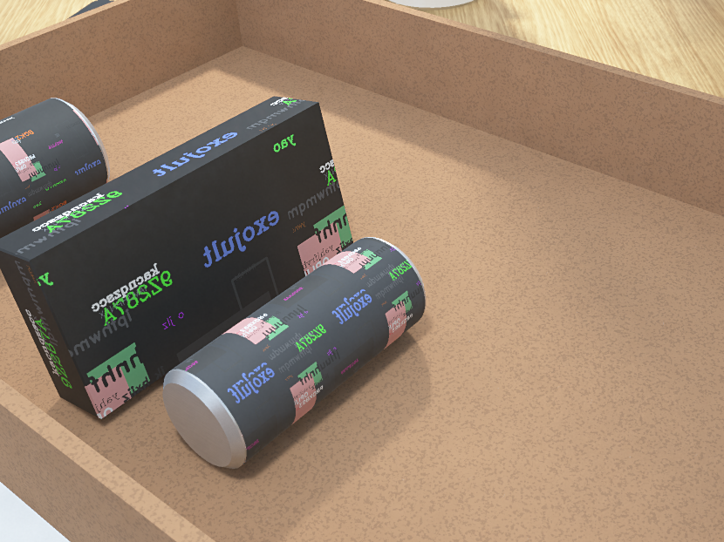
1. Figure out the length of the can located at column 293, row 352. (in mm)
138 mm
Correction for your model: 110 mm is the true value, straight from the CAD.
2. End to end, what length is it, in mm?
110 mm
